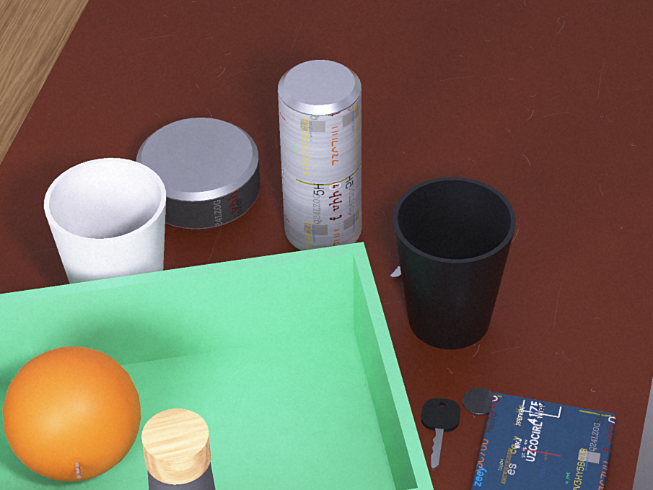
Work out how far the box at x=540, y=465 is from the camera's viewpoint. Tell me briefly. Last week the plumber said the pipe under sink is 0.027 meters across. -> About 1.018 meters.
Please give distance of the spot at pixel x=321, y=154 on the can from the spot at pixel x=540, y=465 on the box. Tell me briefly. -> Approximately 0.245 meters.
